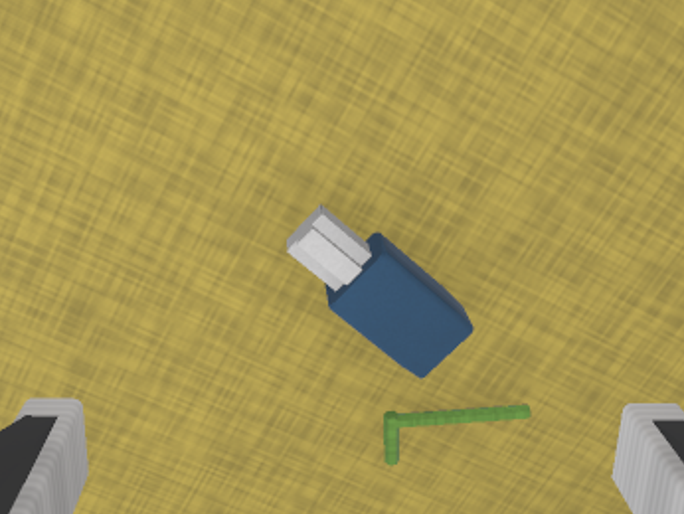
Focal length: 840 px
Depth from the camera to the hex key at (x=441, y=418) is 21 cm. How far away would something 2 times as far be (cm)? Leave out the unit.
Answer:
42
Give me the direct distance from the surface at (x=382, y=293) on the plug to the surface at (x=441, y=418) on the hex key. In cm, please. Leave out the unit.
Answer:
4.5
